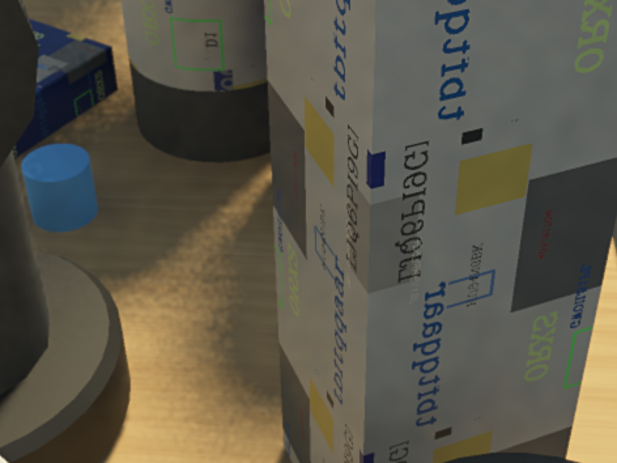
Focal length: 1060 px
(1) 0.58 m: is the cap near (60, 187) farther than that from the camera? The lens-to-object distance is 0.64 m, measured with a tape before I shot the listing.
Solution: Yes
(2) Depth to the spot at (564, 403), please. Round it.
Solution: 0.43 m
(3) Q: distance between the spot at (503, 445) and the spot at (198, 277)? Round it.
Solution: 0.25 m
